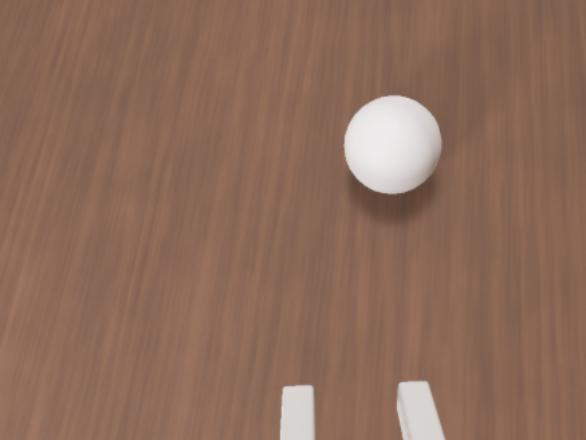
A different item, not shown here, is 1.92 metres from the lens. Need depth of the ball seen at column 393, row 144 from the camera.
0.2 metres

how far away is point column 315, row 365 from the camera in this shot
0.21 metres

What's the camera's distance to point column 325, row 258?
0.23 metres

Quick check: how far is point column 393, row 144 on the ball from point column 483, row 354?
0.09 metres

